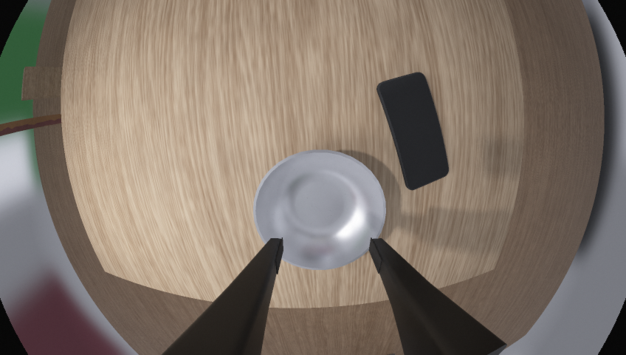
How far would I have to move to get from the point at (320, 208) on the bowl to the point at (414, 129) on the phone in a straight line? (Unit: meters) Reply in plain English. From the point at (320, 208) on the bowl to the point at (414, 129) on the phone it is 0.155 meters.
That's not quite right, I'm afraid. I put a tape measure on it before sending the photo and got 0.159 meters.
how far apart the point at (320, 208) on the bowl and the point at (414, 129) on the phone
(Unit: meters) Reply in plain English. Taking depth into account, the point at (320, 208) on the bowl and the point at (414, 129) on the phone are 0.159 meters apart.
